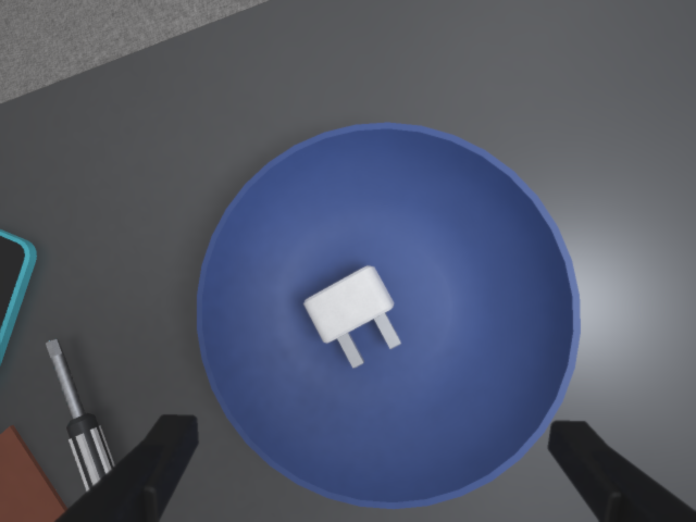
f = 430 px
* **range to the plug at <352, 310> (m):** 0.22
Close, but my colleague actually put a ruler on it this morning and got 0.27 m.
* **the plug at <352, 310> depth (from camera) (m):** 0.27
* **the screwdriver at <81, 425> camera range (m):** 0.32
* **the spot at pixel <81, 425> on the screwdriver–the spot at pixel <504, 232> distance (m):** 0.33
